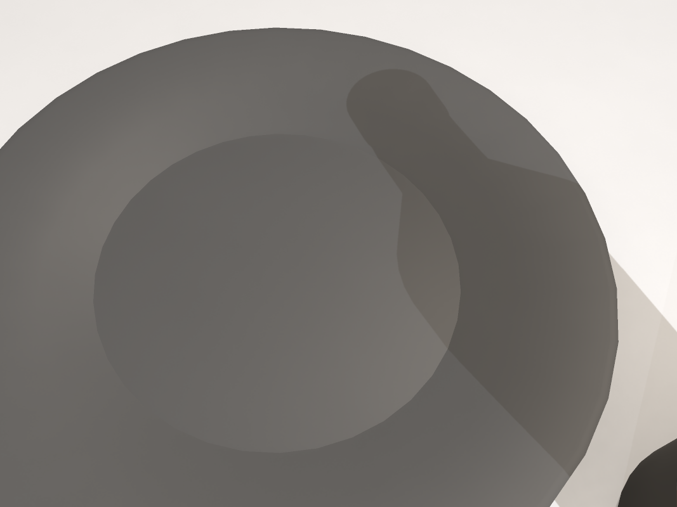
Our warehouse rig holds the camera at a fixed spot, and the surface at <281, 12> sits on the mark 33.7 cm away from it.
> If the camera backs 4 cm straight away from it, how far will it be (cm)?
37.7 cm
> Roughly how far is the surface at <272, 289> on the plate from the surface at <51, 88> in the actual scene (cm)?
15.7 cm
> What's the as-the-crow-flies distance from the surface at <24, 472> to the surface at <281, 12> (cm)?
25.2 cm
